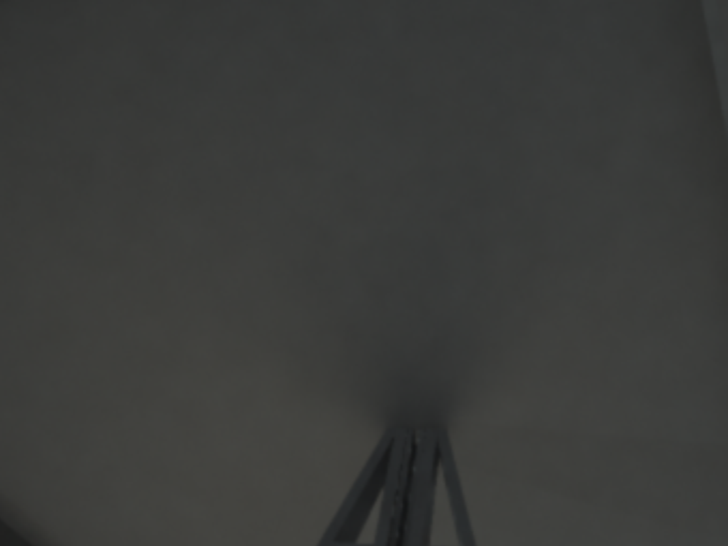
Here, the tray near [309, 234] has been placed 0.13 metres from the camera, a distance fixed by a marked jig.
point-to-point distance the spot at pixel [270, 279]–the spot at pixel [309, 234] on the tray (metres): 0.01
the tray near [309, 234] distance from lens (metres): 0.13
